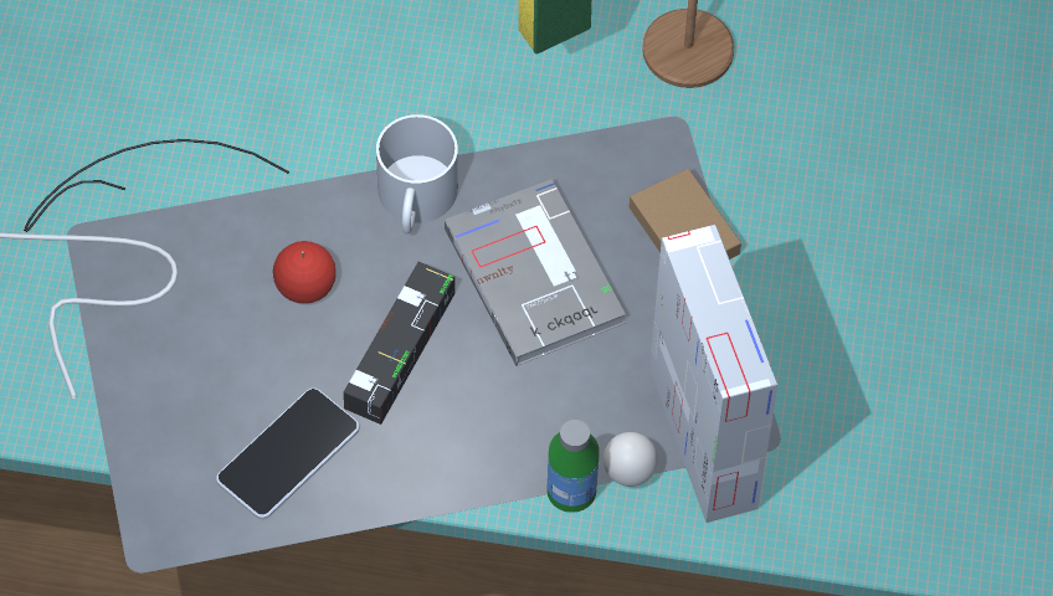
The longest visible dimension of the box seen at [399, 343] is 0.18 m.
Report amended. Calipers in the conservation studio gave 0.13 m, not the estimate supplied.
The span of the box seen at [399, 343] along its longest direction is 0.13 m.
